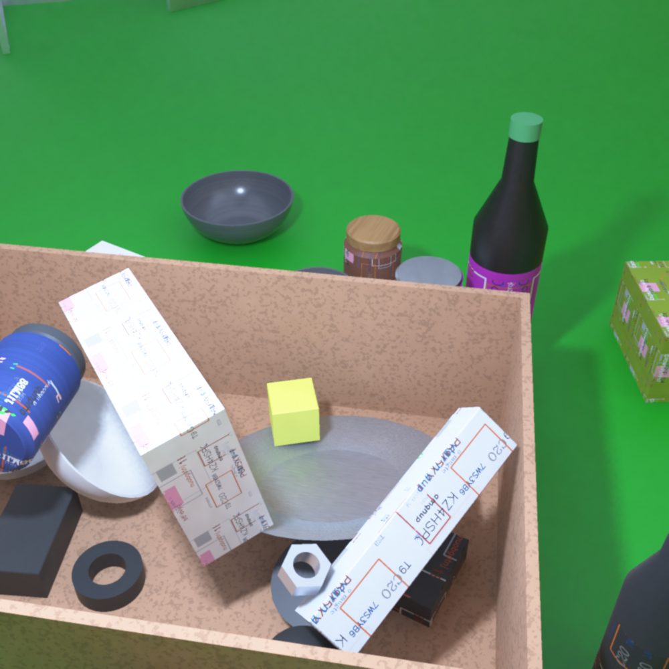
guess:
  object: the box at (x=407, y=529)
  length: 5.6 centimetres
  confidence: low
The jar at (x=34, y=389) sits 66.3 centimetres from the camera.
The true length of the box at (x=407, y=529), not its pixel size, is 20.3 centimetres.
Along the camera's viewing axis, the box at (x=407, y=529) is 61.3 centimetres out.
